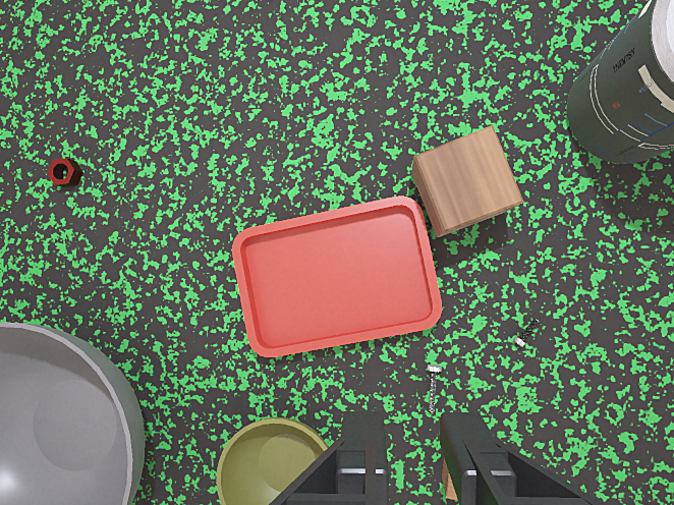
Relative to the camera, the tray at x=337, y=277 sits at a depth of 31.7 centimetres.
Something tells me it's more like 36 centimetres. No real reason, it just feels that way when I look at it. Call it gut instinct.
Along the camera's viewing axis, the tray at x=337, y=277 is 31.7 centimetres out.
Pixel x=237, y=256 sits 31.5 centimetres from the camera.
